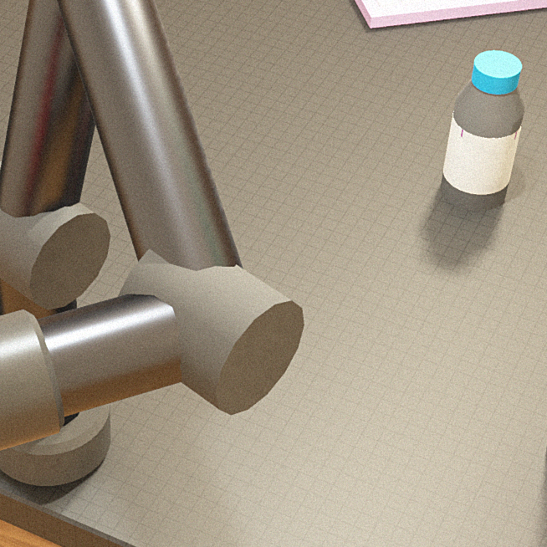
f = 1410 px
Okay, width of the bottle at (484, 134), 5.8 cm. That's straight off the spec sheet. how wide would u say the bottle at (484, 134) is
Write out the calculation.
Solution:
True span ≈ 5.8 cm, as given
Answer: 5.8 cm
